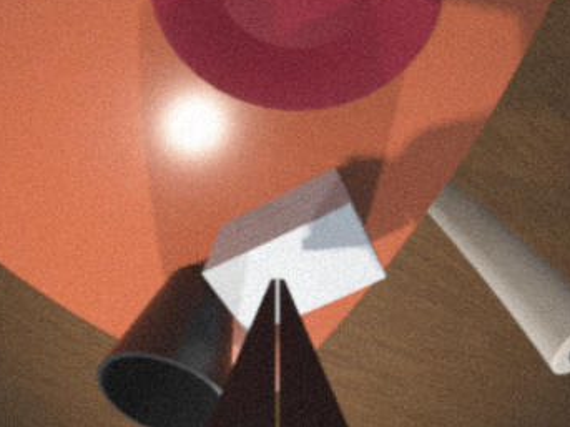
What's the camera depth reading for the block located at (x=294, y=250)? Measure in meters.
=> 0.188 meters
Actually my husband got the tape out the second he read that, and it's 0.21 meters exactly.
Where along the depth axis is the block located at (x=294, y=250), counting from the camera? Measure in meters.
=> 0.21 meters
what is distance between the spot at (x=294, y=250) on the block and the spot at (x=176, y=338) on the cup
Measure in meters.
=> 0.092 meters
